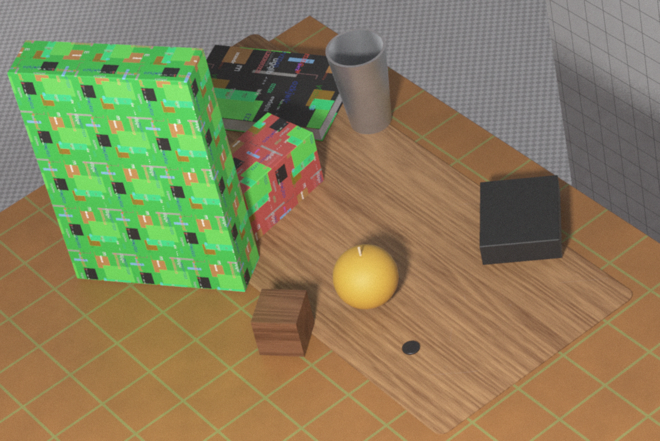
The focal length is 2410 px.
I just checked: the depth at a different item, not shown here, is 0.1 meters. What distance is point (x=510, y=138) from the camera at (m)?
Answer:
around 3.98 meters
